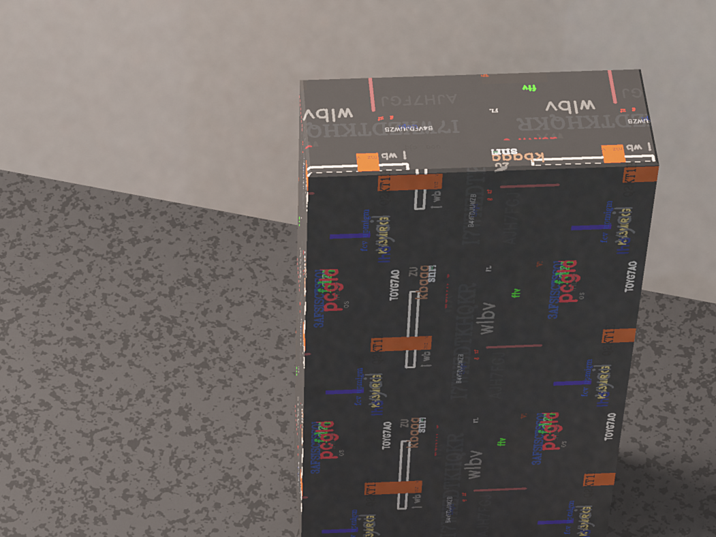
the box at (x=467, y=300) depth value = 839 millimetres
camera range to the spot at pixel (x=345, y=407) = 870 millimetres
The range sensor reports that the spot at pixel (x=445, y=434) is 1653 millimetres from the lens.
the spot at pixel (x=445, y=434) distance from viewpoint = 1653 millimetres
